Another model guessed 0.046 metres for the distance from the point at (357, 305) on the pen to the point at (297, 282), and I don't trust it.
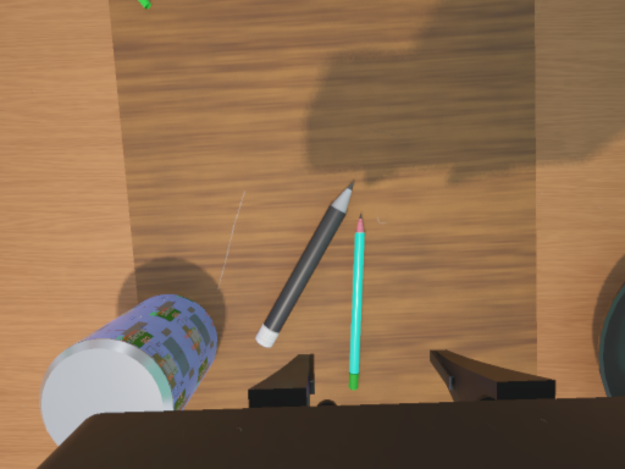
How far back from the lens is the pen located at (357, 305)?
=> about 0.329 metres
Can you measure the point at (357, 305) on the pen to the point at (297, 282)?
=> about 0.049 metres
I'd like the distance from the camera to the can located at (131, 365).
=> about 0.23 metres
